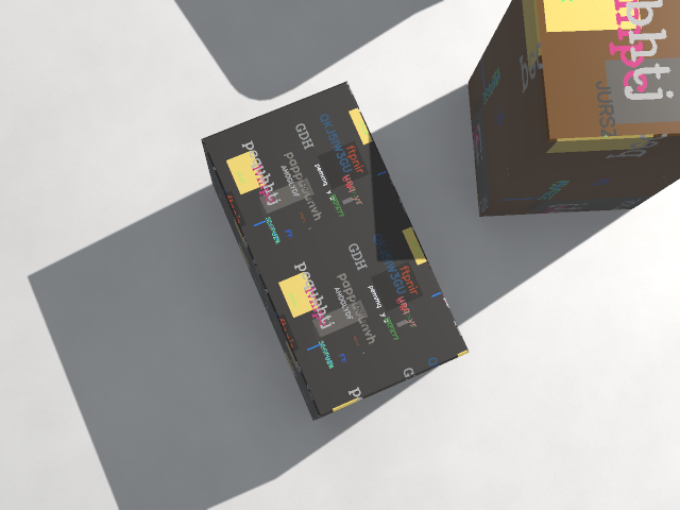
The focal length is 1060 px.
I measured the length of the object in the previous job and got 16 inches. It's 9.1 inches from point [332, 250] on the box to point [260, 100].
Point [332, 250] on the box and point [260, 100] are 9.1 inches apart.
